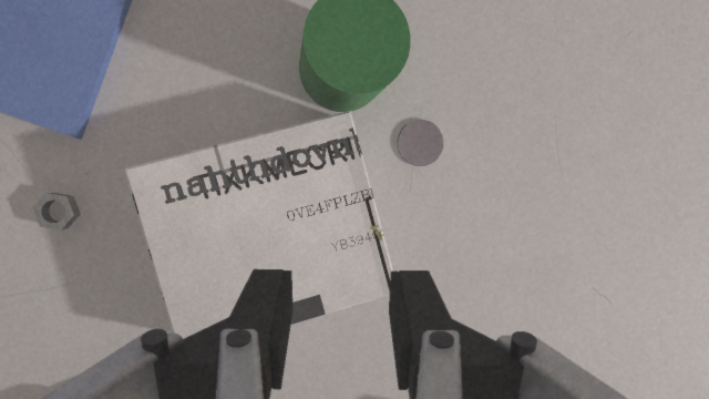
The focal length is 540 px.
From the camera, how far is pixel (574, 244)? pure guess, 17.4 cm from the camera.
I'd estimate 23.5 cm.
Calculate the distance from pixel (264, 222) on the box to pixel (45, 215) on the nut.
That's roughly 8.5 cm.
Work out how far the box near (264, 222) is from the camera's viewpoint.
19 cm, roughly.
